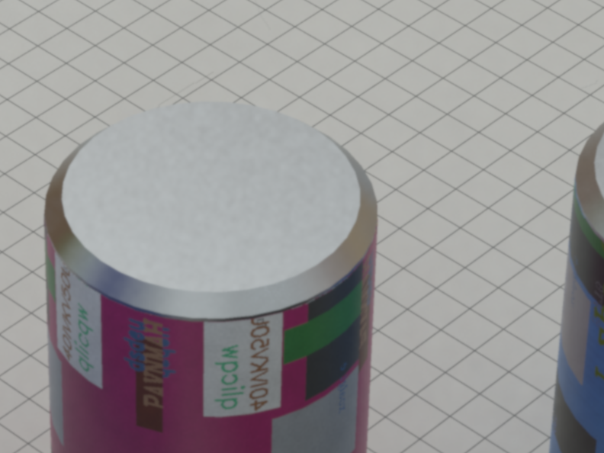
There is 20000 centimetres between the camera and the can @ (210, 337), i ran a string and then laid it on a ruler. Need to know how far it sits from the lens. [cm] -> Roughly 77 centimetres. The 20000 centimetres figure must have the wrong number or unit.
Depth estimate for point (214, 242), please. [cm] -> 78 centimetres.
